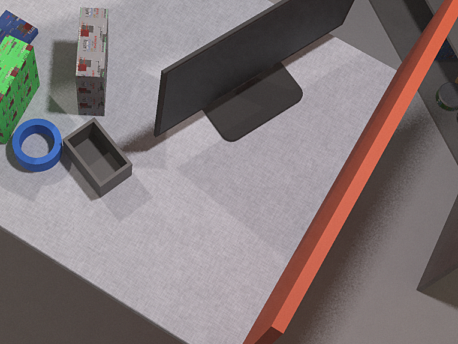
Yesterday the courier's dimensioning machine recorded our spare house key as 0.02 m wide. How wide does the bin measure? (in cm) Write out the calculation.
Depth ≈ 191.5 cm
Edge pixels: (80, 170), (114, 143)
Size in the image = √((114 − 80)² + (170 − 143)²) = 43 px
Focal length ≈ 900 px
Real size = depth × size in the image ÷ focal length = 191.5 × 43 ÷ 900 = 9.1 cm
